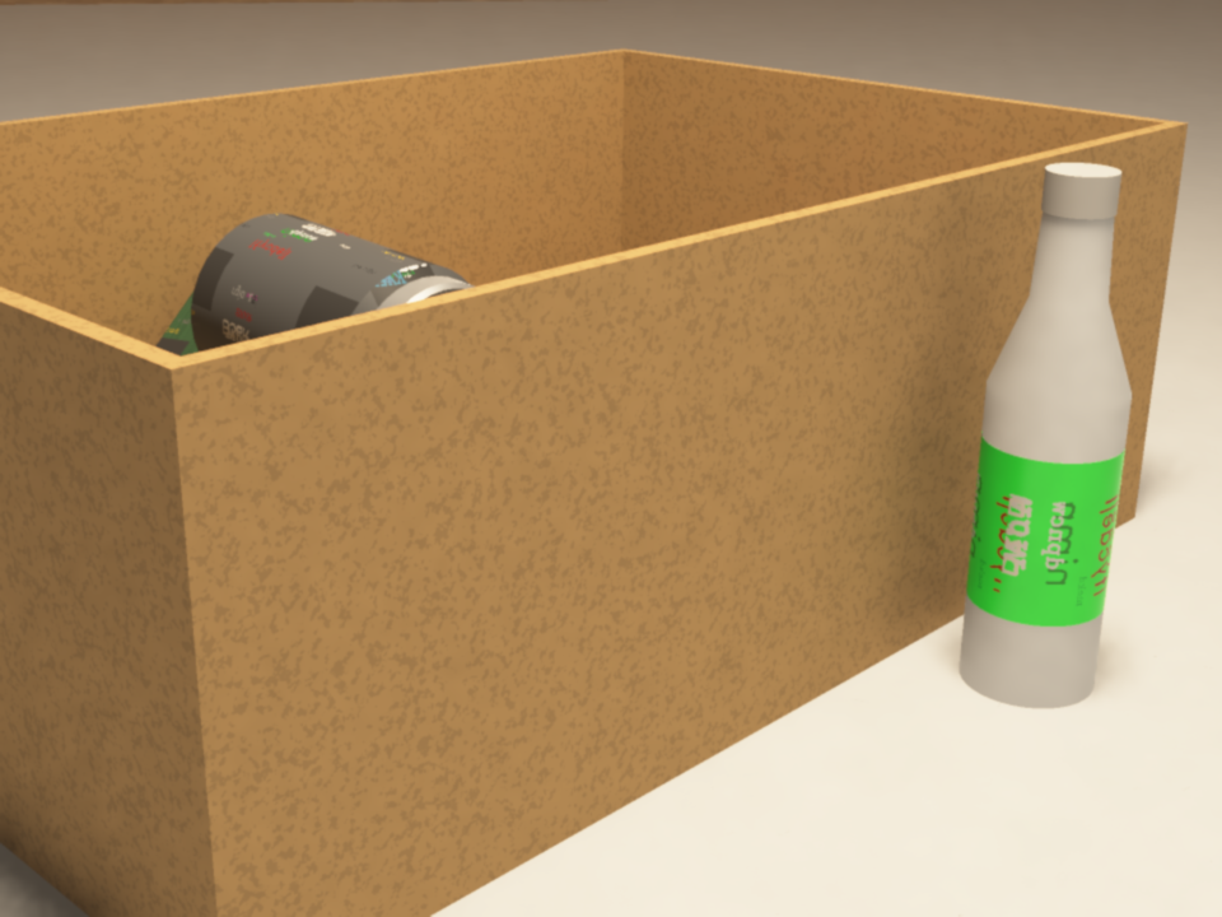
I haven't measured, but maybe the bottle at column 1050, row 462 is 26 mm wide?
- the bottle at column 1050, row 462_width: 58 mm.
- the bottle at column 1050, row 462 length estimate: 235 mm.
